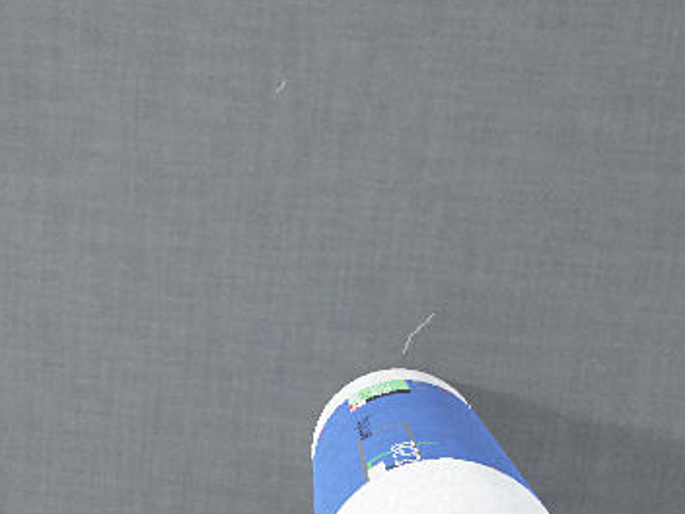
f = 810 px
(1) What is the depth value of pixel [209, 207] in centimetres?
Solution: 27.1
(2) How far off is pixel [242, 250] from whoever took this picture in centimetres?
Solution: 27.3
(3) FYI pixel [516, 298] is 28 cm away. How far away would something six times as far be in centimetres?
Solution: 168
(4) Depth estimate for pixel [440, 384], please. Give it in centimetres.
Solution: 27.2
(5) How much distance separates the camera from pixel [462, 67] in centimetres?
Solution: 27.1
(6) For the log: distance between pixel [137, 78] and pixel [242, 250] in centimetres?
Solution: 6.7
